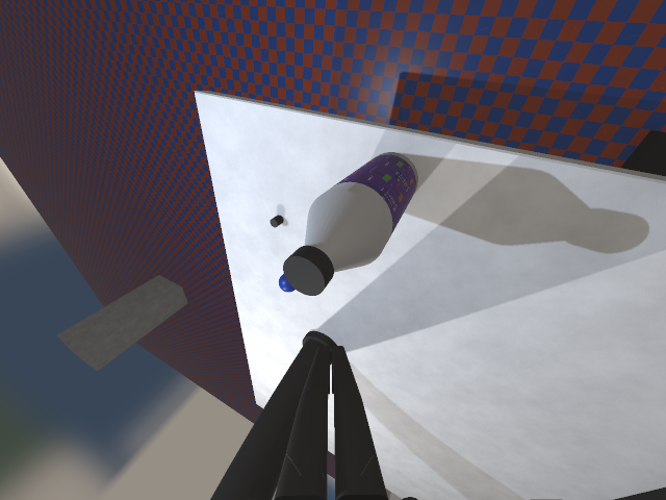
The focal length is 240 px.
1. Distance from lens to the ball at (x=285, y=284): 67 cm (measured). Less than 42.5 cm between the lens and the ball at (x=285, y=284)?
No.
